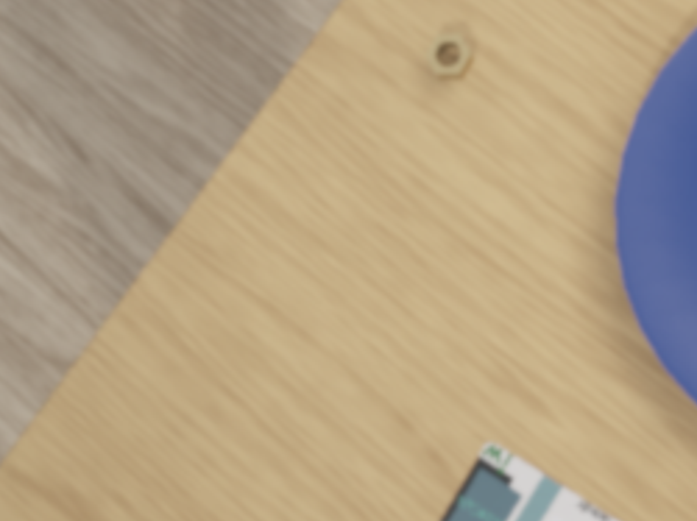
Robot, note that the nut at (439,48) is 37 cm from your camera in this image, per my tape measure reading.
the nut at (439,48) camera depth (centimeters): 37
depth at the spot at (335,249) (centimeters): 38.4
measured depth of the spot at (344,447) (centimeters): 37.6
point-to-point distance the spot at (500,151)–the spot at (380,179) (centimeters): 5.1
